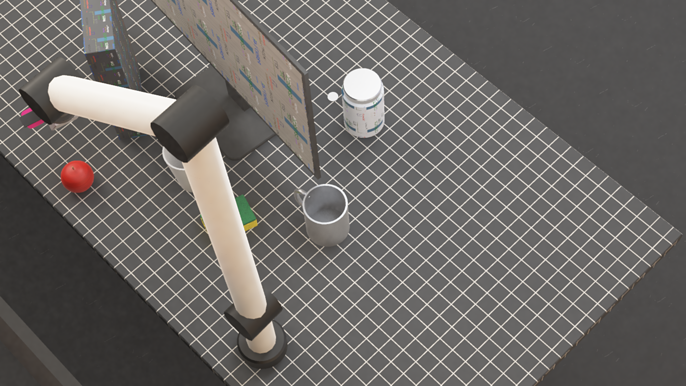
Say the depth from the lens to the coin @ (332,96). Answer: 2.48 meters
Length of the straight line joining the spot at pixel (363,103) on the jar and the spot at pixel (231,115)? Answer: 0.3 meters
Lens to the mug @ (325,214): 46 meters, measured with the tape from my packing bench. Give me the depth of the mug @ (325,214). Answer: About 2.35 meters, going by the photo. Is 46 meters a typo?
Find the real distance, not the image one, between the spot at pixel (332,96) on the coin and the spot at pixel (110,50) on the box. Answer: 0.5 meters
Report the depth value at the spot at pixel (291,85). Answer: 2.06 meters
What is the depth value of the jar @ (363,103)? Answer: 2.32 meters
